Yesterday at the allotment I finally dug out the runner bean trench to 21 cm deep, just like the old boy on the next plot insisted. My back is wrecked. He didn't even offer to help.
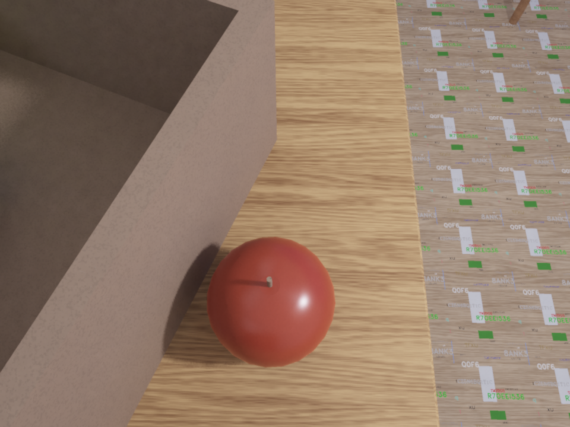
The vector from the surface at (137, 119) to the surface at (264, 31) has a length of 15 cm.
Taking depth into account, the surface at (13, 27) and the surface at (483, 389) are 114 cm apart.
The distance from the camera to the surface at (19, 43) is 33 cm.
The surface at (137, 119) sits 33 cm from the camera.
